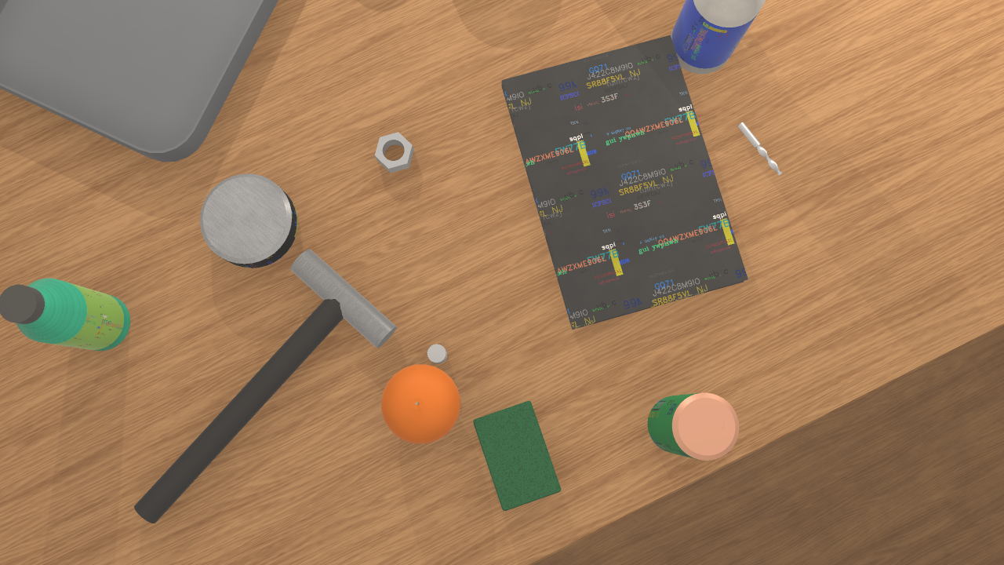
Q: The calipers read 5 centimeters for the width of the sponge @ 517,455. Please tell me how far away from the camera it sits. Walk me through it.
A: Actual size ~ 5.0 cm, as given
Edges: (488, 465), (545, 445)
Apparent size = sqrt((545 - 488)**2 + (465 - 445)**2) = 60 px
Focal length ~ 920 px
Depth = focal length * actual size / apparent size = 920 * 5.0 / 60 = 76.7 cm
